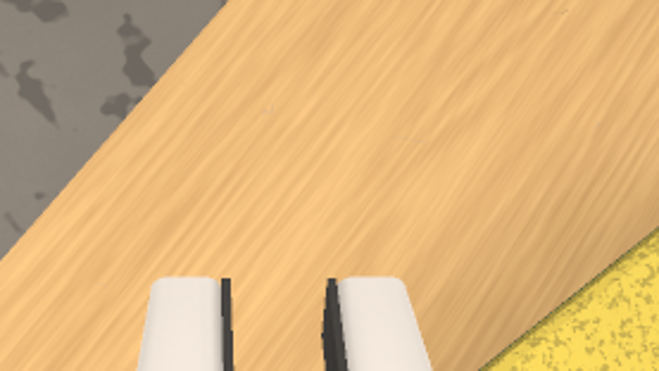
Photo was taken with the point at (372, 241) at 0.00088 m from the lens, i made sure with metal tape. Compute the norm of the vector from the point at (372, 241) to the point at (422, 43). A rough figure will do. 0.05 m.
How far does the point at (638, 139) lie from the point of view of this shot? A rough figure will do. 0.3 m.
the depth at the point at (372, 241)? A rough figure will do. 0.00088 m can't be right. It looks like about 0.27 m.
